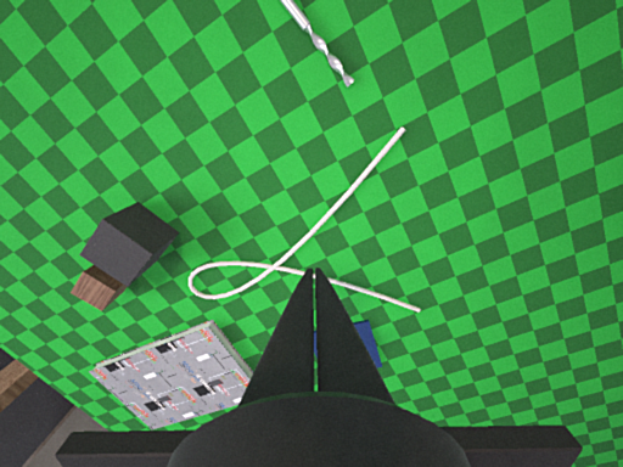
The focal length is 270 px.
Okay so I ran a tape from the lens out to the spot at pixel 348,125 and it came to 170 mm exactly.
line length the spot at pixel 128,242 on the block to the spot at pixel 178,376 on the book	155 mm
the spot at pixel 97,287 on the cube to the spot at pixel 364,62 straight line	235 mm
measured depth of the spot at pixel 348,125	170 mm
